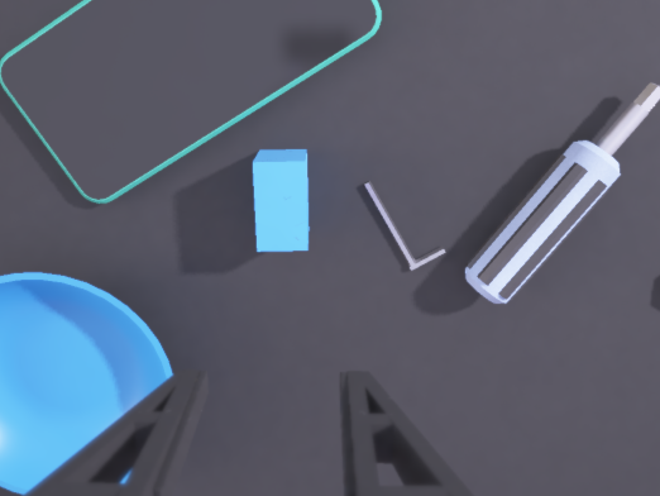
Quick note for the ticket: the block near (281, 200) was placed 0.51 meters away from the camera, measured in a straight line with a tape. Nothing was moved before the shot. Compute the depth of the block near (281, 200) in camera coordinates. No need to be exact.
That's 0.51 meters.
